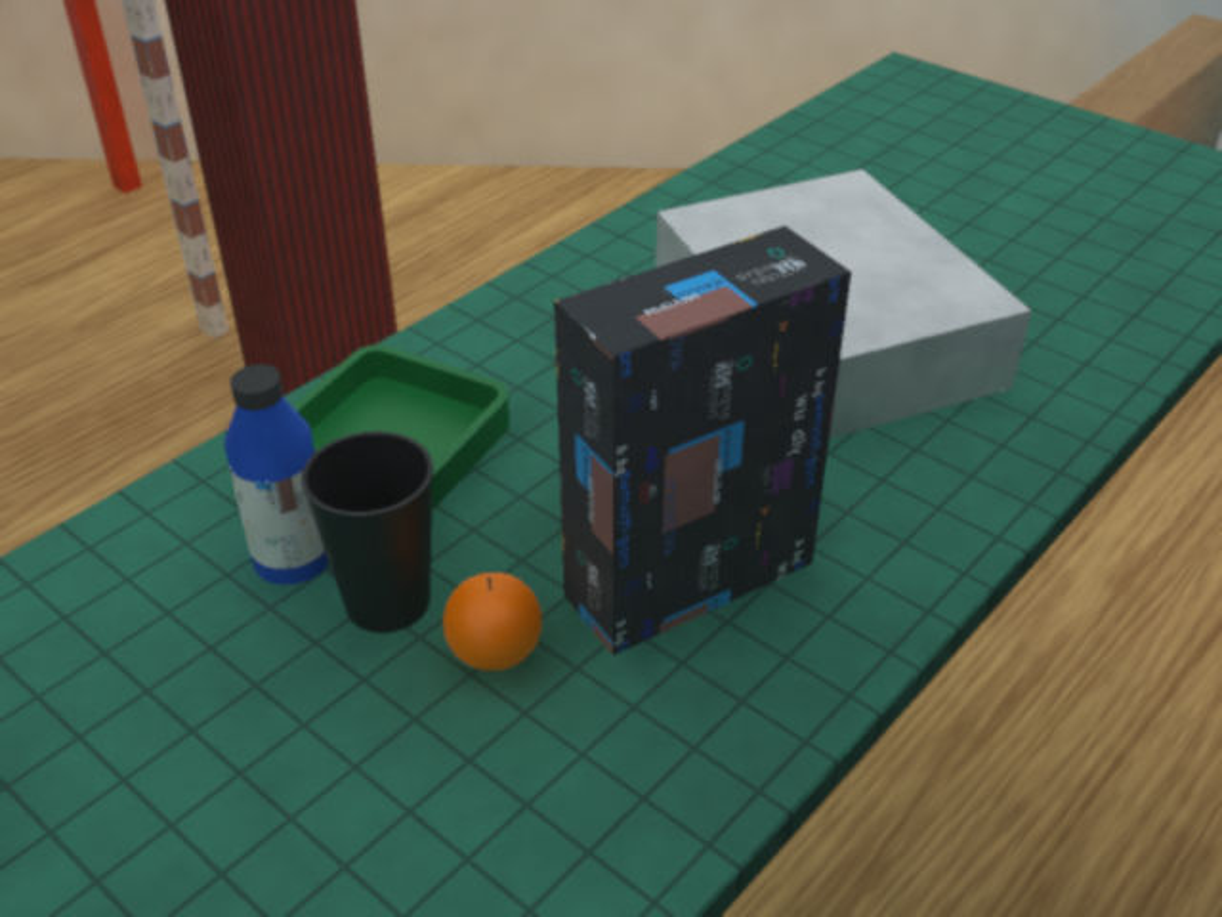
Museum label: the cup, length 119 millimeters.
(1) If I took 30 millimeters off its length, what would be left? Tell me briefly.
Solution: That comes to 89 millimeters.
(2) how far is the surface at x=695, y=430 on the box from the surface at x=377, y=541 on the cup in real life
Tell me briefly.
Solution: Straight line: 190 millimeters.
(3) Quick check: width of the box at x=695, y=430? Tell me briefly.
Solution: 162 millimeters wide.
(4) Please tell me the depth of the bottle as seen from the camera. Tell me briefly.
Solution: Depth: 772 millimeters.
